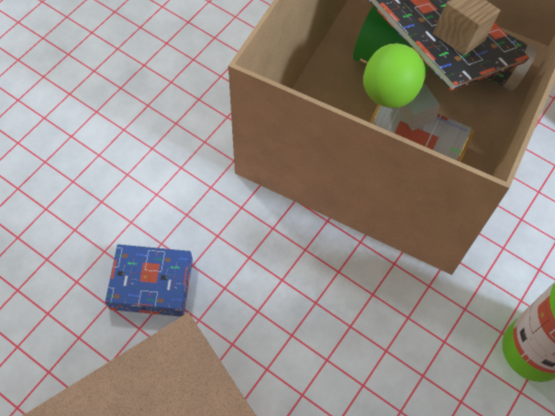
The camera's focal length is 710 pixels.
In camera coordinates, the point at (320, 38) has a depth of 39 inches.
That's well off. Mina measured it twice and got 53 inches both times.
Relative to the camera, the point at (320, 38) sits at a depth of 53 inches.
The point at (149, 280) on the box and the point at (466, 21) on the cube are 24 inches apart.
